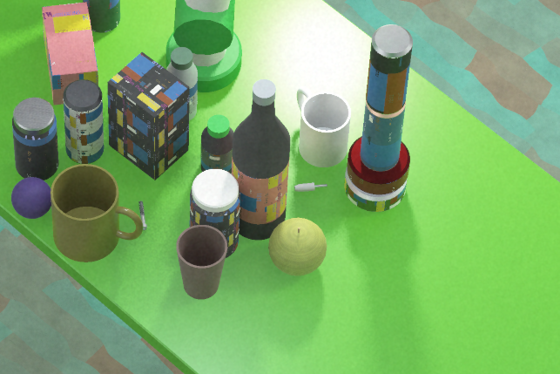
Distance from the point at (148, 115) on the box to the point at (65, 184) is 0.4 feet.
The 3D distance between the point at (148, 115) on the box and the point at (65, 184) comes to 0.4 feet.
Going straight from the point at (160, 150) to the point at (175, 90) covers 0.3 feet.
